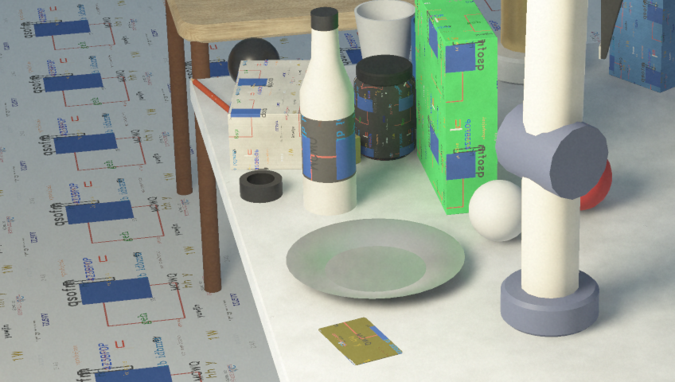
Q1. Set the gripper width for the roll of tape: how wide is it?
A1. About 0.05 metres.

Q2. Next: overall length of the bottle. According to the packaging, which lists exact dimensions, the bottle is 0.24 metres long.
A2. 0.24 metres.

